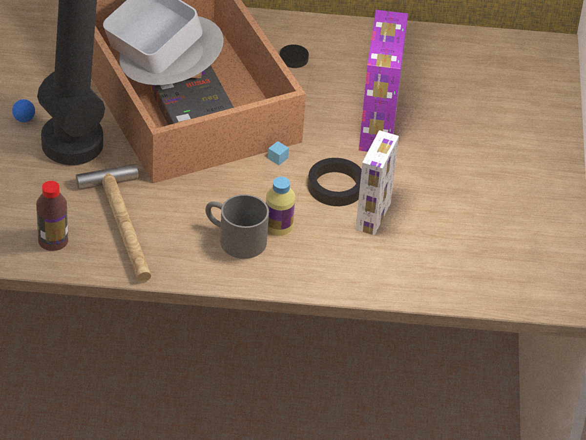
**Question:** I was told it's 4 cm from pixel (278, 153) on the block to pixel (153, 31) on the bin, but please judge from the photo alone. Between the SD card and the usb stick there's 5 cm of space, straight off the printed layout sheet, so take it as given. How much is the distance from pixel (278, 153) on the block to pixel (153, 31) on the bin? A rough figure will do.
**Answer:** Roughly 36 cm in a straight line.

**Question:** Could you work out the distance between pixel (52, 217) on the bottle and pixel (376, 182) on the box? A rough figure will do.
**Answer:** Close to 56 cm.

